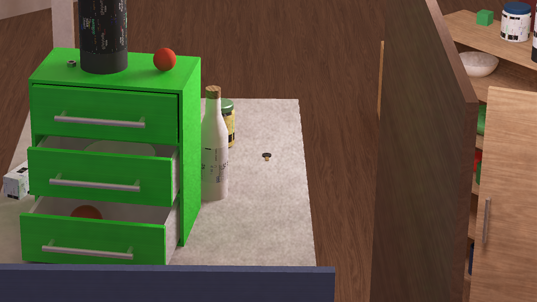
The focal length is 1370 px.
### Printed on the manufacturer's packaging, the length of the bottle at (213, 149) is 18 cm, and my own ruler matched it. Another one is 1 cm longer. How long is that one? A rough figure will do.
19 cm

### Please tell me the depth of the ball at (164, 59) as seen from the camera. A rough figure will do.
approx. 188 cm

